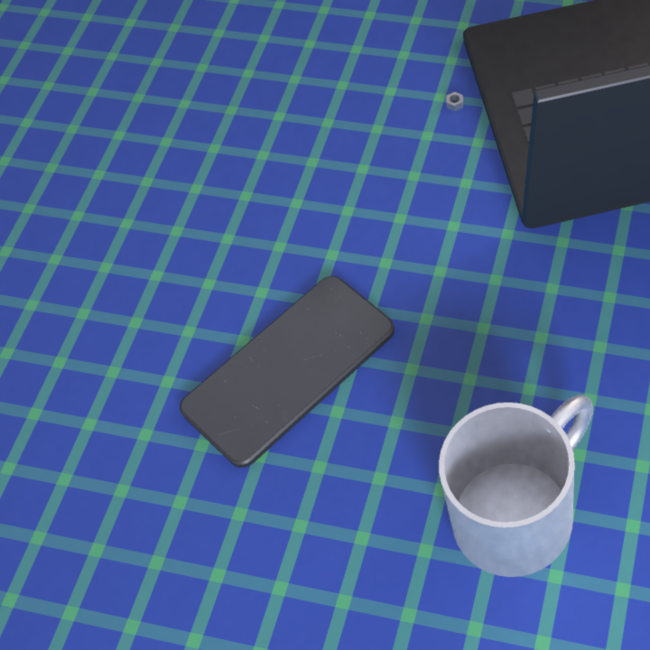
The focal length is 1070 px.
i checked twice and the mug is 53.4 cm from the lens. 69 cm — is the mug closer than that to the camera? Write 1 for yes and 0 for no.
1
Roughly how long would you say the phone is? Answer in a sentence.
The longest visible dimension of the phone is 11.3 cm.
